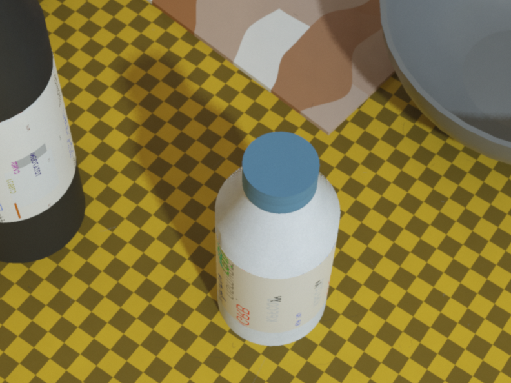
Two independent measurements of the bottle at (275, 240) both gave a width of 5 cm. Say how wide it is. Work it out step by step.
Actual size = 5.0 cm (as stated)
So the width is 5.0 cm.
